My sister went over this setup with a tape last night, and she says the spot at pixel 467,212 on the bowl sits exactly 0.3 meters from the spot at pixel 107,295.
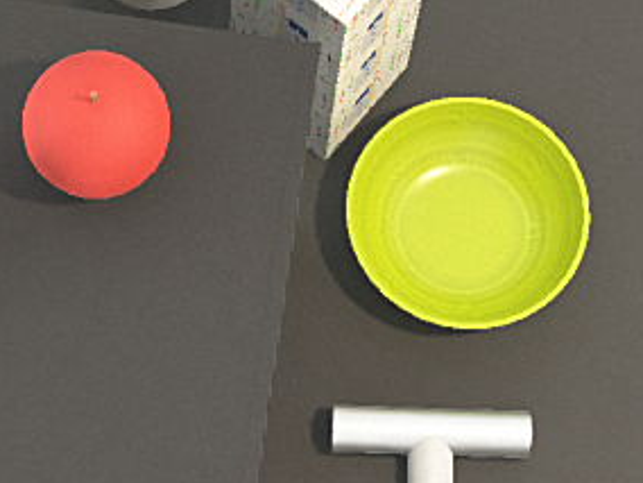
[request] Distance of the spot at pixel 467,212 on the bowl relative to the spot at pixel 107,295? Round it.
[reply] 0.3 meters
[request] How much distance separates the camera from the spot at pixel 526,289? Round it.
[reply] 1.3 meters
